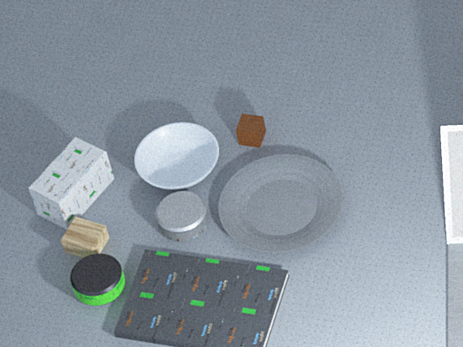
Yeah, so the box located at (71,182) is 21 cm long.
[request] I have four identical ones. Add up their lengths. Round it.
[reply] It works out to 84 cm.
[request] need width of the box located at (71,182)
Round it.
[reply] 13 cm
